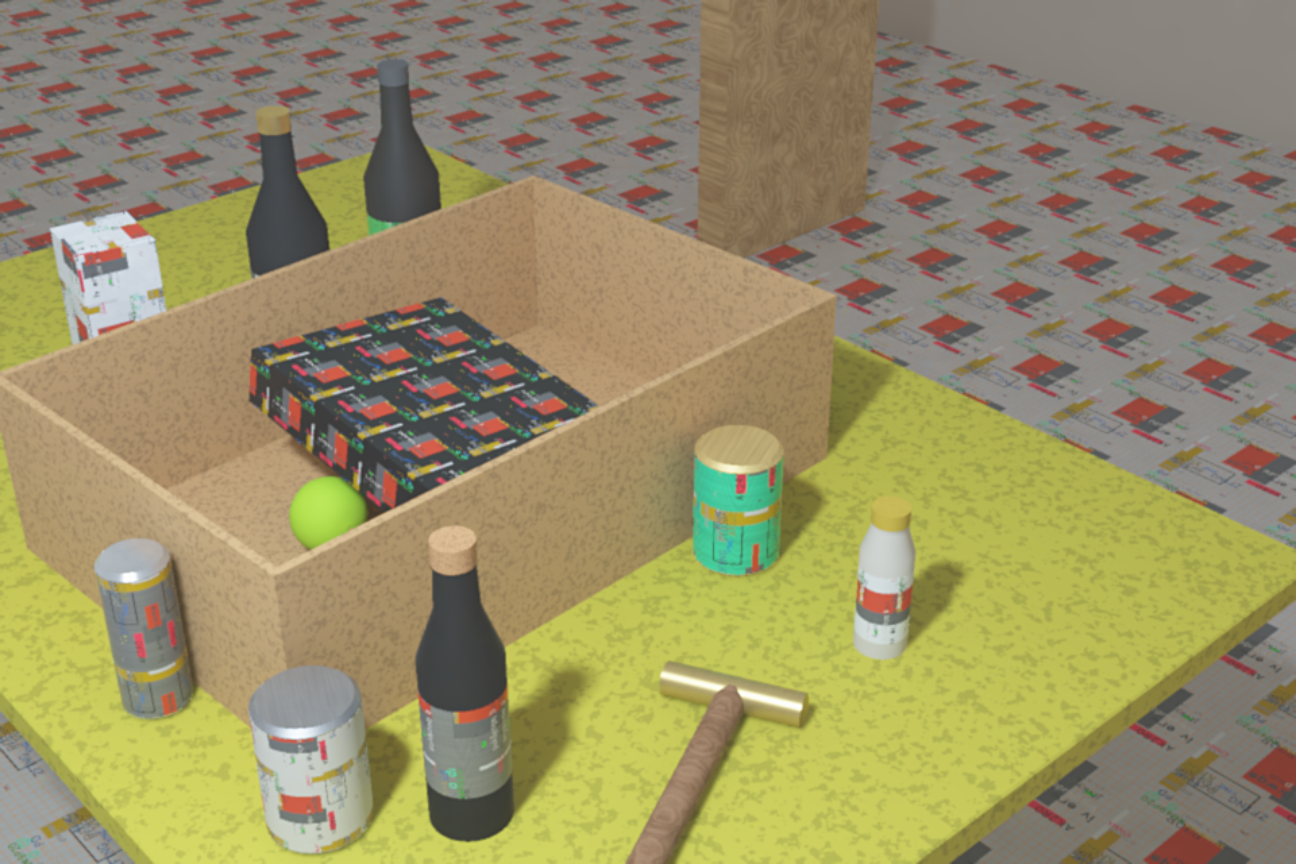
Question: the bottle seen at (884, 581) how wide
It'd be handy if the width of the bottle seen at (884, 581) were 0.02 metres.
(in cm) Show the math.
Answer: Depth ≈ 131.4 cm
Opposite edges: (857, 575), (913, 580)
Size in the image = √((913 − 857)² + (580 − 575)²) = 56 px
Focal length ≈ 1710 px
Actual size = depth × size in the image / focal length = 131.4 × 56 / 1710 = 4.3 cm
